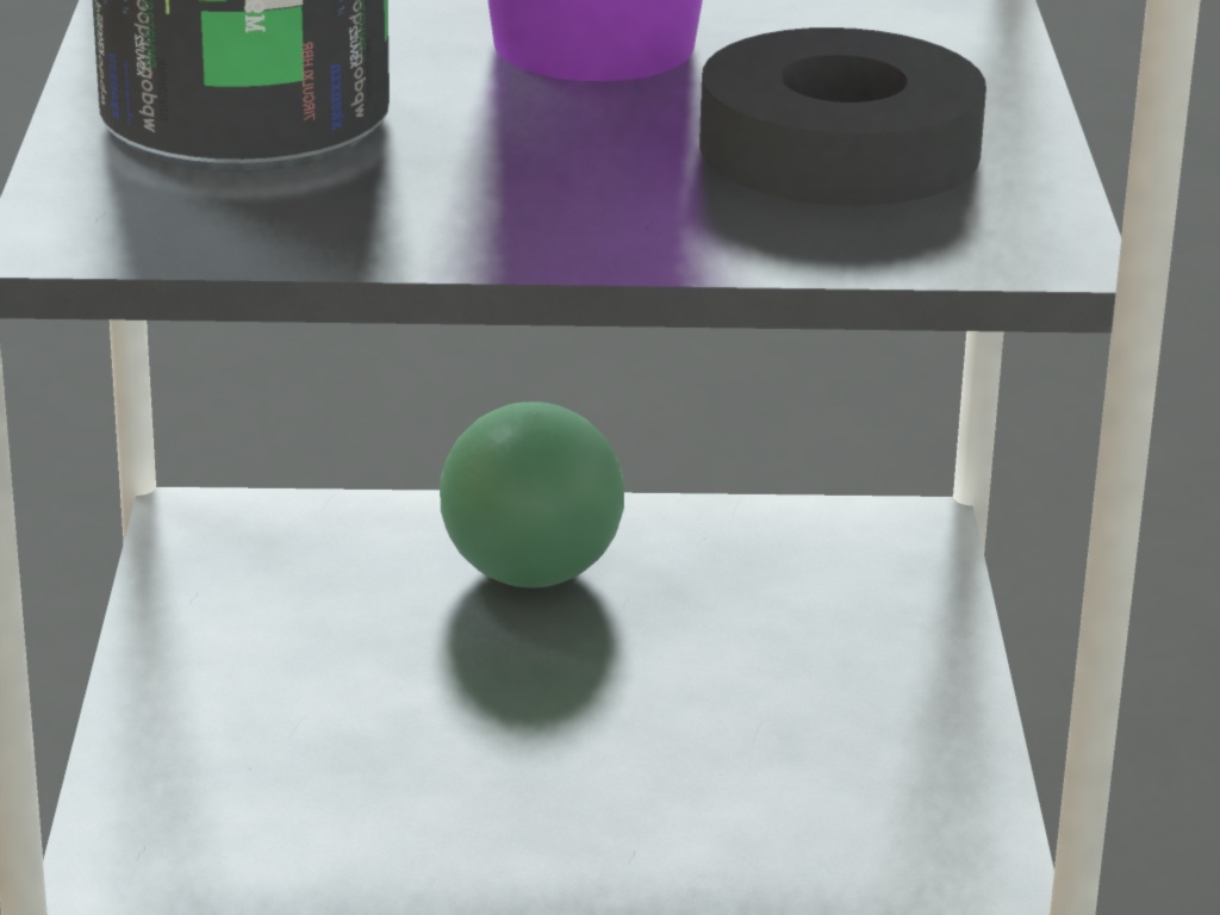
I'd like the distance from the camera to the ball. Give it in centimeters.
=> 93.5 cm.
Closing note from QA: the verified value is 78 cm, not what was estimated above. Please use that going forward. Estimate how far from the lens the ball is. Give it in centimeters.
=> 78 cm.
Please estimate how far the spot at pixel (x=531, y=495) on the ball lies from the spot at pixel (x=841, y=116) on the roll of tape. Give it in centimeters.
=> 17.2 cm.
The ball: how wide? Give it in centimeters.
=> 4.6 cm.
